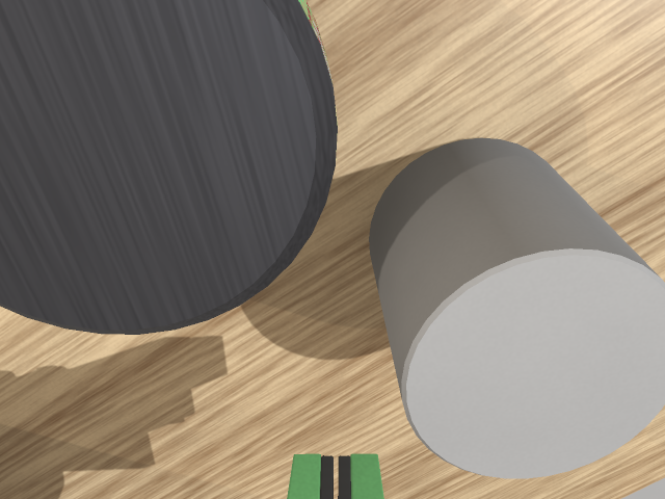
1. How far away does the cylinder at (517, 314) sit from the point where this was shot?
0.106 metres
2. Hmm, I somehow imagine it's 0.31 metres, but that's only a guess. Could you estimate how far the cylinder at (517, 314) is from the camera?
0.106 metres
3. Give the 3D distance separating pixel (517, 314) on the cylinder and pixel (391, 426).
0.097 metres
